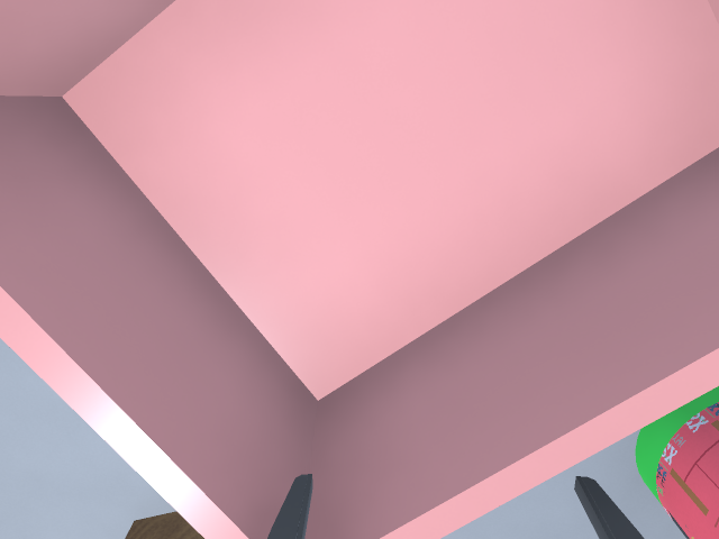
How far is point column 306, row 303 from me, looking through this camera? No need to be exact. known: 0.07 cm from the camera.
That 0.07 cm doesn't fit this picture. I'd estimate 18 cm.
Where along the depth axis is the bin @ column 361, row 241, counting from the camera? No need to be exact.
about 17 cm
